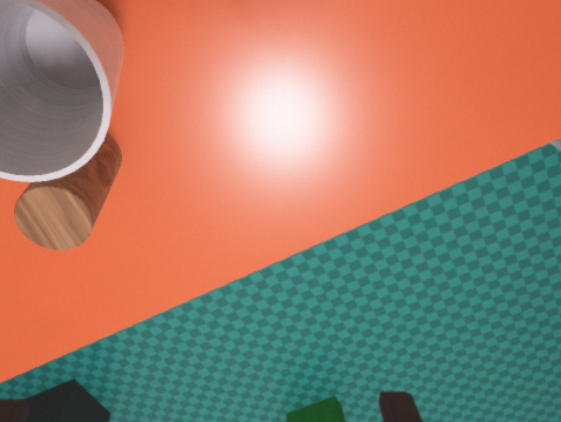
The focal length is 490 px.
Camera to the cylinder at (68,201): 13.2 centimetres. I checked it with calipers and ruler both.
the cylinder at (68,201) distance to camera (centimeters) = 13.2
